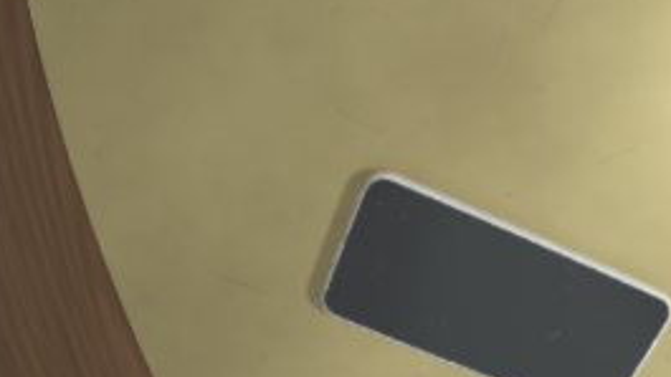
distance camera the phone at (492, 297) I'd say 11.2 in.
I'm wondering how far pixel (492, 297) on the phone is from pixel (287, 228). Roughly 3.9 in.
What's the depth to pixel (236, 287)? Approximately 12.6 in.
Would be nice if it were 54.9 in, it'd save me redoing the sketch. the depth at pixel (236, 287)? 12.6 in, roughly.
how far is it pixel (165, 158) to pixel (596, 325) Close to 8.4 in.
